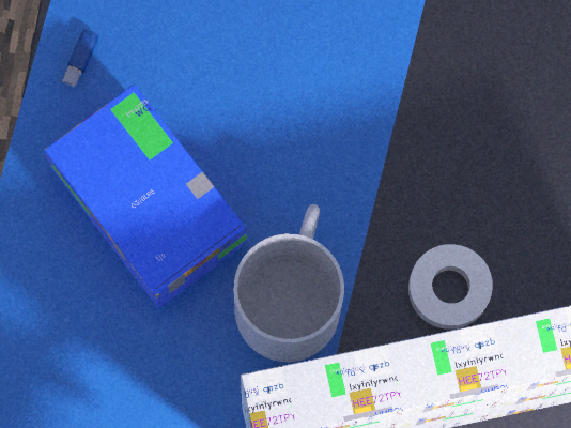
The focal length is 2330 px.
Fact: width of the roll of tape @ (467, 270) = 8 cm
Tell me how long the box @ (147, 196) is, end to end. 19 cm
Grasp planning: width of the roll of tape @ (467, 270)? 8 cm
